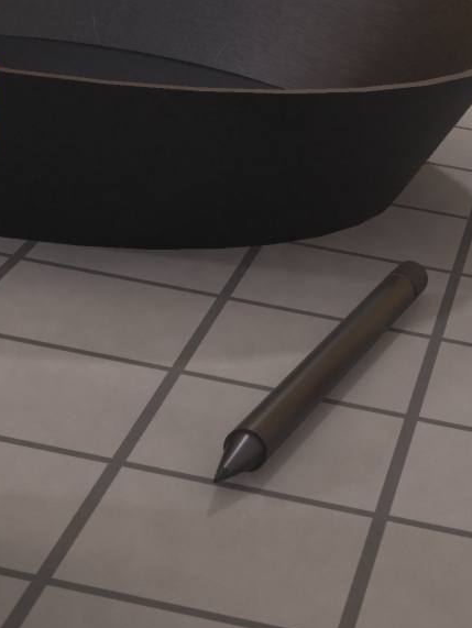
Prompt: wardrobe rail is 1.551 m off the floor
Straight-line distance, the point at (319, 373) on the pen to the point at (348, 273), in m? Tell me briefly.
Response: Roughly 0.087 m.

